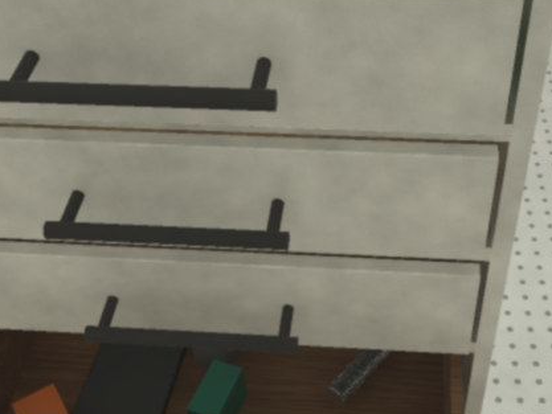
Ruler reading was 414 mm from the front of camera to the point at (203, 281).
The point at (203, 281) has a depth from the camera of 414 mm.
